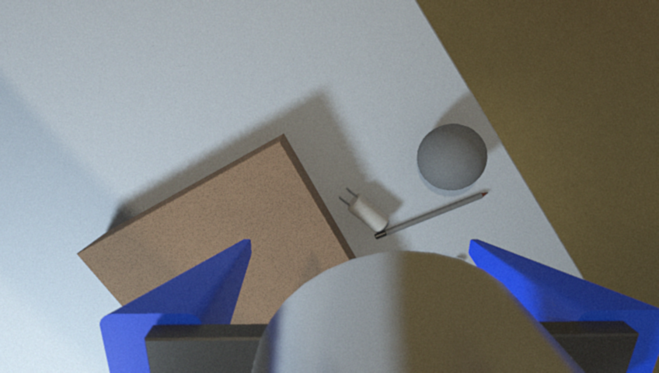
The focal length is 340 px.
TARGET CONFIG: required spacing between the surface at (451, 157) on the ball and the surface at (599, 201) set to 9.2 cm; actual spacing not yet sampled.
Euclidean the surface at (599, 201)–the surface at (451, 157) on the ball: 136.2 cm.
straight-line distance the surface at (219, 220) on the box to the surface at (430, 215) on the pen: 22.9 cm.
